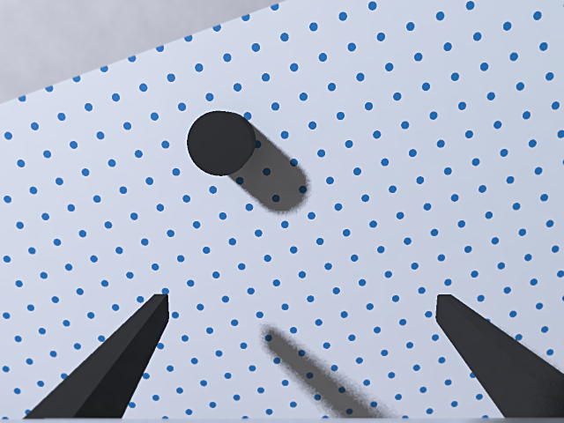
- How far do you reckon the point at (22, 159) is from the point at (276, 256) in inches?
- Around 4.7 inches.
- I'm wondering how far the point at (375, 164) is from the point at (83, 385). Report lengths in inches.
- Around 5.6 inches.
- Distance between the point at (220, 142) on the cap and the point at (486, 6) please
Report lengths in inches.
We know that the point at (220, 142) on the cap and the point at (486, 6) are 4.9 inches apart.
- 4.9 inches.
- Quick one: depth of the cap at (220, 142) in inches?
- Around 6.6 inches.
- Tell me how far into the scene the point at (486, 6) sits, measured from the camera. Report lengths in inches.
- Around 7.2 inches.
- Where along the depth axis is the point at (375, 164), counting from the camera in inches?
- Around 7.7 inches.
